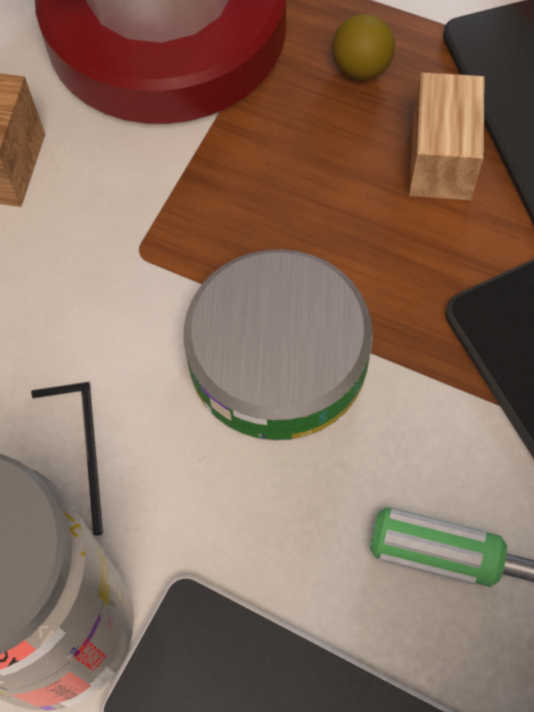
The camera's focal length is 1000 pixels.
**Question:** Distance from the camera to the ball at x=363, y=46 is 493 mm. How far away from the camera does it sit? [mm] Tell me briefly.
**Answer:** 493 mm, going by the figure you gave.

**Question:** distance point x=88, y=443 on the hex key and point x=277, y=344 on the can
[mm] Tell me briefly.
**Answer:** Straight line: 94 mm.

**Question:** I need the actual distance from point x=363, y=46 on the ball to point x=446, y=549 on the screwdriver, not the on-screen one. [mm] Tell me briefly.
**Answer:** 249 mm

